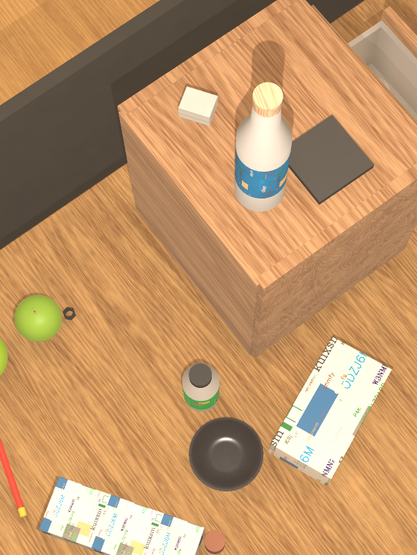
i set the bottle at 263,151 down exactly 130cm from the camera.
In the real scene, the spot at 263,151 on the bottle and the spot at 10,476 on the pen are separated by 68.4cm, point to point.
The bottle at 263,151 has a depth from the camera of 130cm.
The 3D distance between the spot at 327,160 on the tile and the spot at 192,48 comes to 46.8cm.
